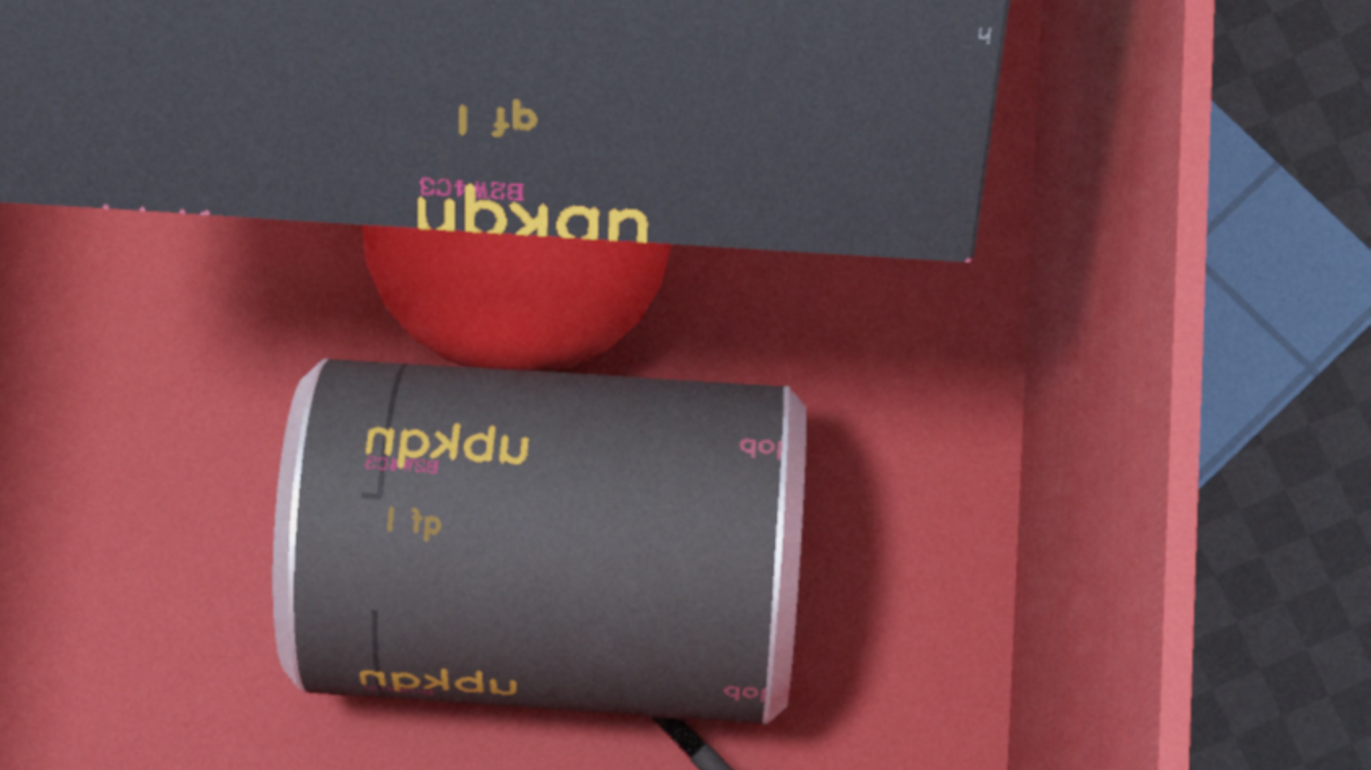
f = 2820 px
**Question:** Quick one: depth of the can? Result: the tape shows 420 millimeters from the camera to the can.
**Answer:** 420 millimeters.

